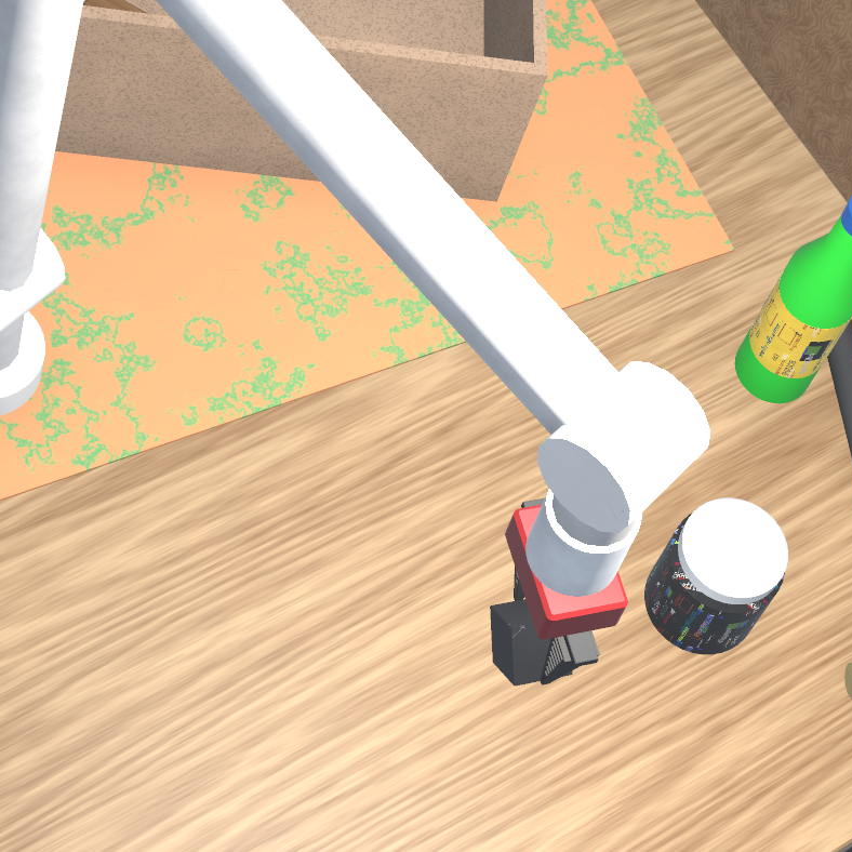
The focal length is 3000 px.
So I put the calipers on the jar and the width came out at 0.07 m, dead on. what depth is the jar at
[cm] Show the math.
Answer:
Actual size ~ 7.0 cm, as given
Opposite edges: (668, 544), (765, 608)
Size in pixels = sqrt((765 - 668)**2 + (608 - 544)**2) = 116 px
Depth = focal length * actual size / size in pixels = 3000 * 7.0 / 116 = 181.0 cm
